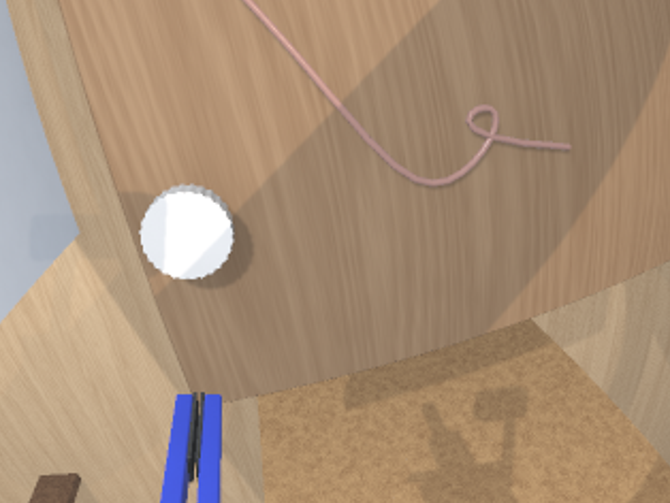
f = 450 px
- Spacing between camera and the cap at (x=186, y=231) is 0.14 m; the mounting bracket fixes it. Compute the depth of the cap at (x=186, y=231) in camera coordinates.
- 0.14 m.
